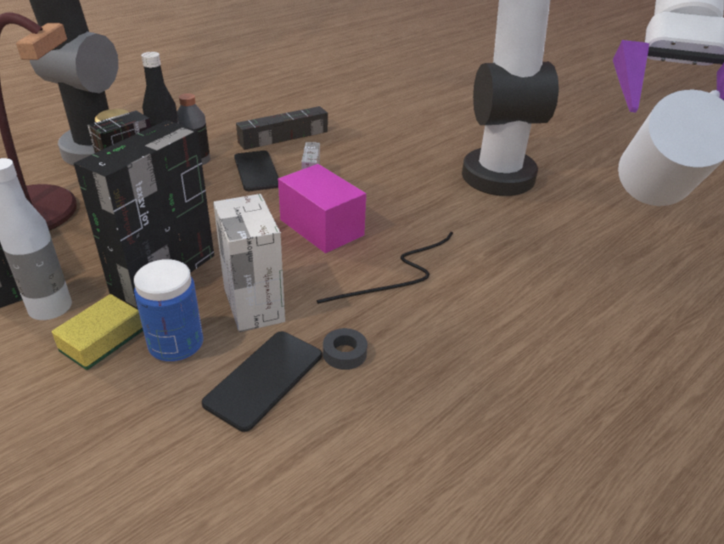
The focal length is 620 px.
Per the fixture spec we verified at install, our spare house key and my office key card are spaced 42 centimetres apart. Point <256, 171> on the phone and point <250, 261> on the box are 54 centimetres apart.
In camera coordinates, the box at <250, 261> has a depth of 95.4 centimetres.
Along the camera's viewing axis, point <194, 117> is 140.7 centimetres out.
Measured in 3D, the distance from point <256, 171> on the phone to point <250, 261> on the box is 54 centimetres.
